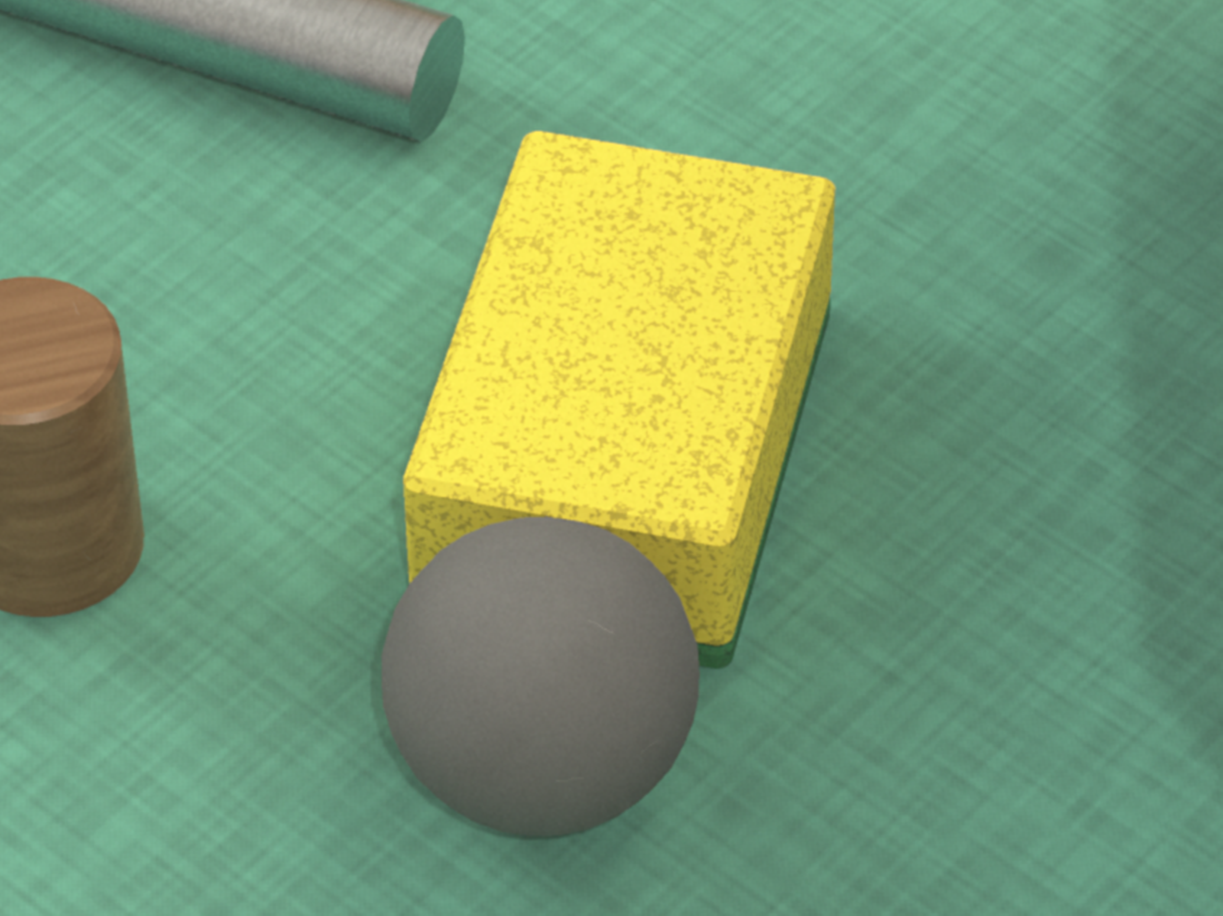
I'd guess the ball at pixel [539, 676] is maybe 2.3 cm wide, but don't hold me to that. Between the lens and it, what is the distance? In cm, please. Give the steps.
Actual size ≈ 5.6 cm
Edges: (382, 676), (698, 676)
Size in the image = 698 − 382 = 316 px
Focal length ≈ 4810 px
Distance from the camera = focal length × actual size / size in the image = 4810 × 5.6 / 316 = 85.2 cm
